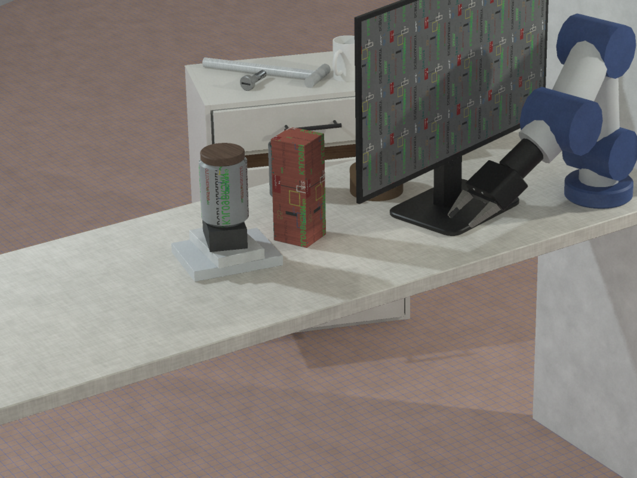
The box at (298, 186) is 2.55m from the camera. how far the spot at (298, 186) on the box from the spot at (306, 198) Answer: Straight line: 0.02m.
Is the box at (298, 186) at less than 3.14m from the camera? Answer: yes
